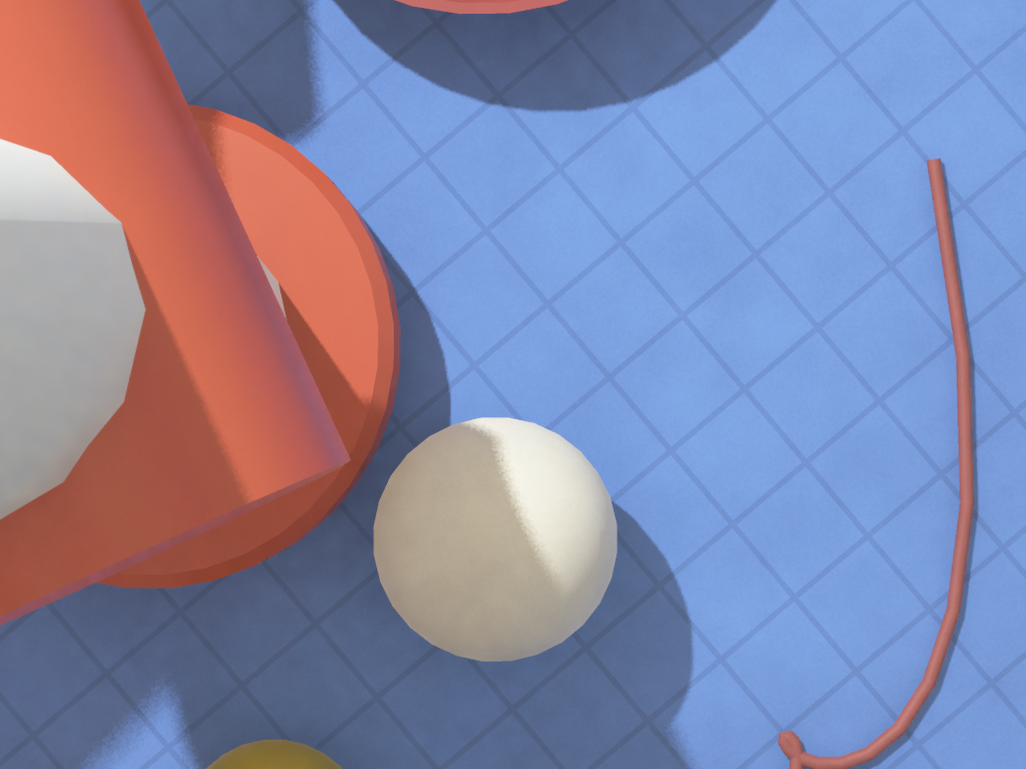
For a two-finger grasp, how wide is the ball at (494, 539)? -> ~65 mm.
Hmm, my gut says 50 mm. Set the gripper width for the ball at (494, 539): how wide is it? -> ~65 mm.
